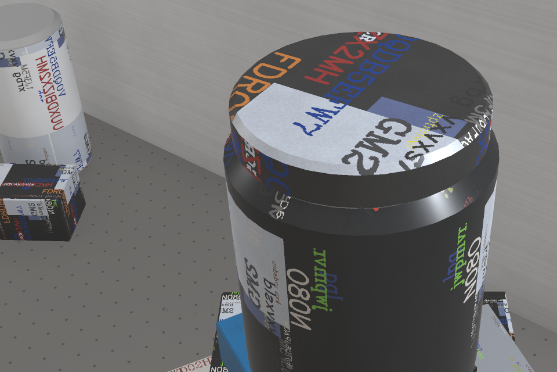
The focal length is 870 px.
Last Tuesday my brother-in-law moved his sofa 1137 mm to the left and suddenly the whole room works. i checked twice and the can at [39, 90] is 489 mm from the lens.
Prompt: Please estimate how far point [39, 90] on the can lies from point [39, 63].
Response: 17 mm

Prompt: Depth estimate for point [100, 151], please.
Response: 556 mm

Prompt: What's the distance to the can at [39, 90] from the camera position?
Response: 489 mm

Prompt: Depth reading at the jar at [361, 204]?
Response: 190 mm

